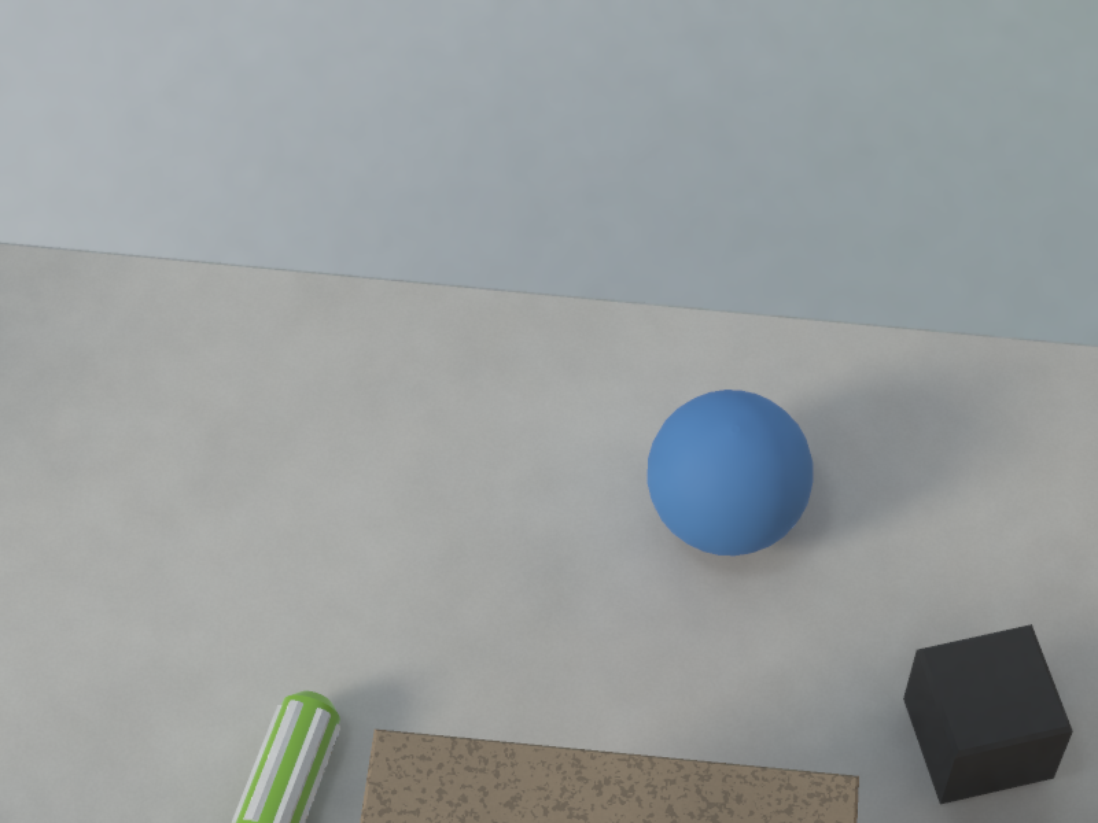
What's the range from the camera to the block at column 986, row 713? 62.7 centimeters
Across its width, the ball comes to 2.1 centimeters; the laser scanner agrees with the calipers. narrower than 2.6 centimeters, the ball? yep
